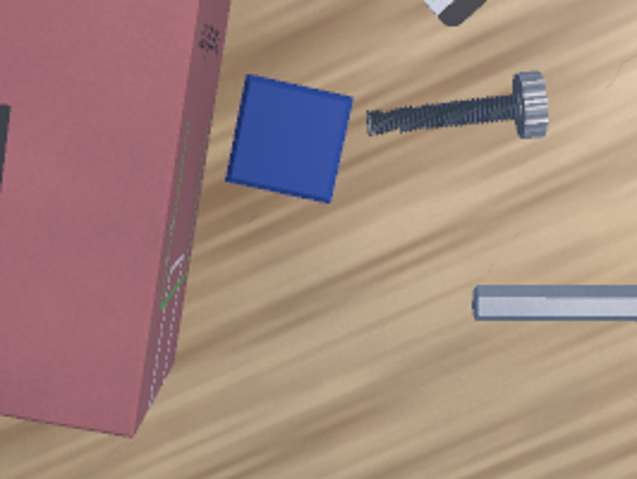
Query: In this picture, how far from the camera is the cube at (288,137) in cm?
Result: 19.8
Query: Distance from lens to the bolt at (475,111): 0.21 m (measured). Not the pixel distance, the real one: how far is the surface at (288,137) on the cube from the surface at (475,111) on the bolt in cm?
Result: 4.2
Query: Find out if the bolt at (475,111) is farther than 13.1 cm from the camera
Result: yes
